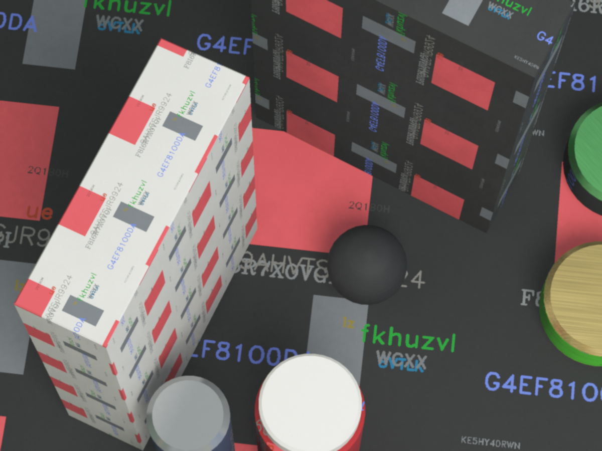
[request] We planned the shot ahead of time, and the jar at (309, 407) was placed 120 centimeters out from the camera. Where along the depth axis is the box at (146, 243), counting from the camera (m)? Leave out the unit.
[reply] 1.093
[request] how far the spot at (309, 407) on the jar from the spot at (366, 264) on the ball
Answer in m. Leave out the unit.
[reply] 0.164
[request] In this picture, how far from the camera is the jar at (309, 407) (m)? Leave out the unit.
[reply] 1.2
